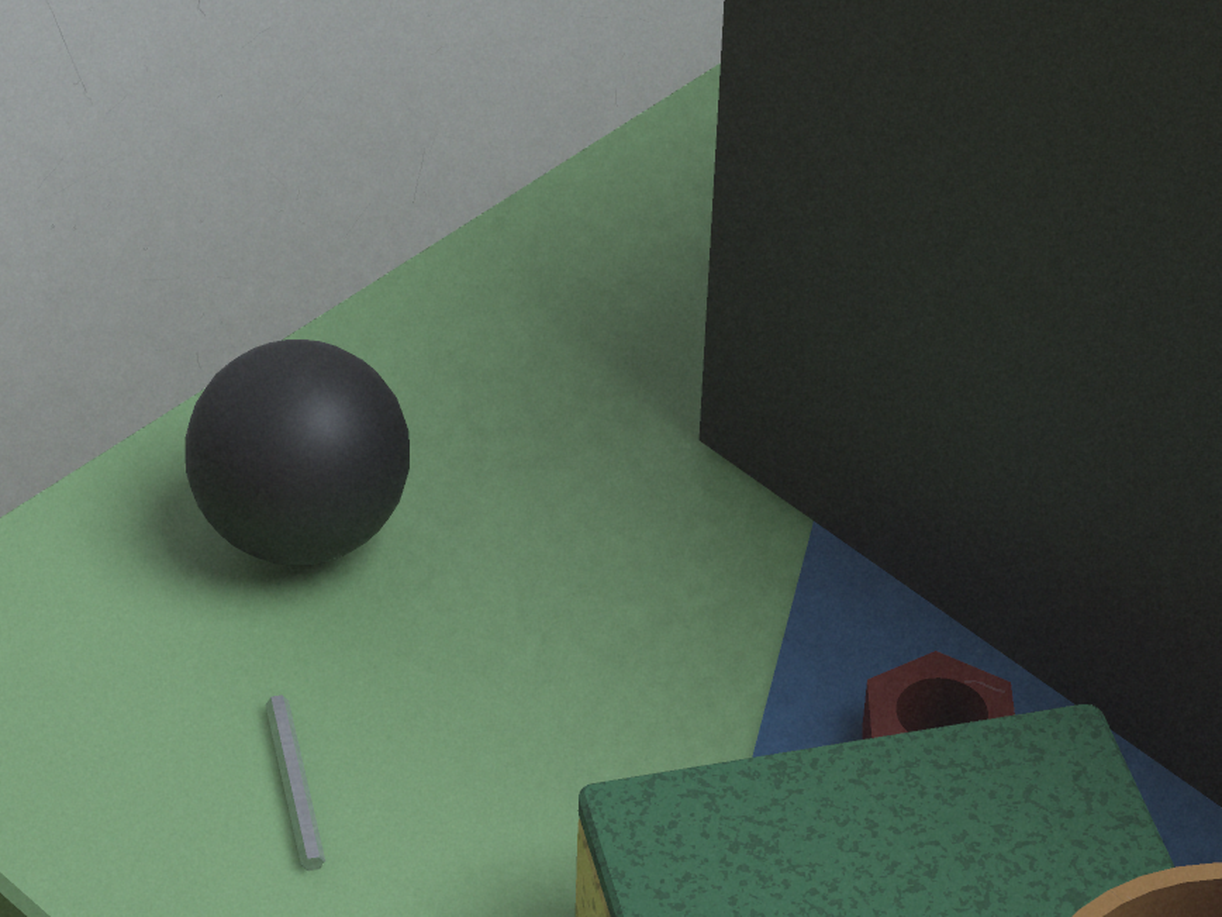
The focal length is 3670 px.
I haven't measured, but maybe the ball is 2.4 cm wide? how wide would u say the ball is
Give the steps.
Distance from the camera ≈ 68.6 cm
Endpoints: (185, 452), (408, 452)
Size in pixels = 408 - 185 = 223 px
True size = distance from the camera × size in pixels / focal length = 68.6 × 223 / 3670 = 4.2 cm
